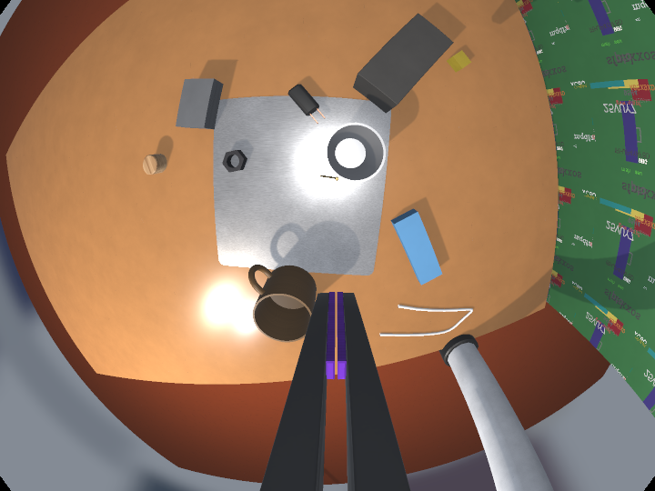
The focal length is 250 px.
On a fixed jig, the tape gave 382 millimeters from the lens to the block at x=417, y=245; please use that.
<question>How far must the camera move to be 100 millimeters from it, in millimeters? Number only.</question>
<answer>282</answer>
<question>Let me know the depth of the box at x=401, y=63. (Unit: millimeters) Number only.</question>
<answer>245</answer>
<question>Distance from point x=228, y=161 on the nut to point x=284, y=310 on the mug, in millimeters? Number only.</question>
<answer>274</answer>
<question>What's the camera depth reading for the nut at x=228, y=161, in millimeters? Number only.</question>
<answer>351</answer>
